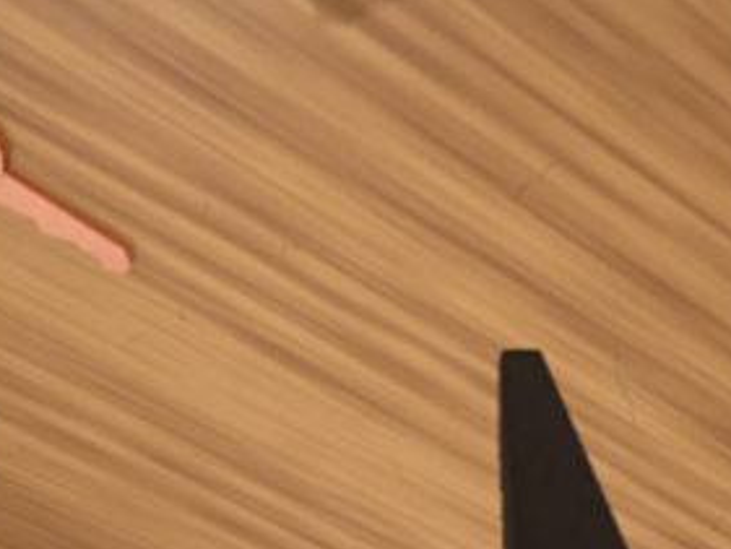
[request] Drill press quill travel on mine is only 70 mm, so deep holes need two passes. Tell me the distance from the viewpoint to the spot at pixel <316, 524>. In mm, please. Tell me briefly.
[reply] Roughly 252 mm.
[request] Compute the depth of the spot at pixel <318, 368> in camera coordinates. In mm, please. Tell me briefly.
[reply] That's 210 mm.
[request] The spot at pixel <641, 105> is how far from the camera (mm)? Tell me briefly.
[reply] I'd estimate 152 mm.
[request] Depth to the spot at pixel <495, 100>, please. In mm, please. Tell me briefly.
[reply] It's roughly 157 mm from the lens.
